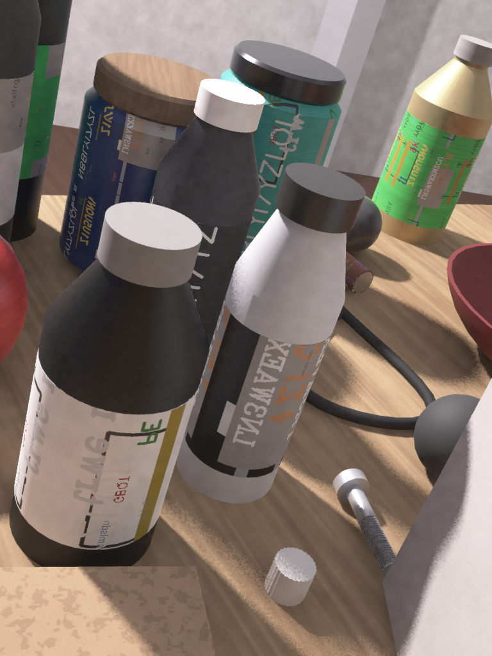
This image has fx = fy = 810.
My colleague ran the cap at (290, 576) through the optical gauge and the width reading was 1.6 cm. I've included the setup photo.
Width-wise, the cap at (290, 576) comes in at 1.6 cm.
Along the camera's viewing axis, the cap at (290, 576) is 29.6 cm out.
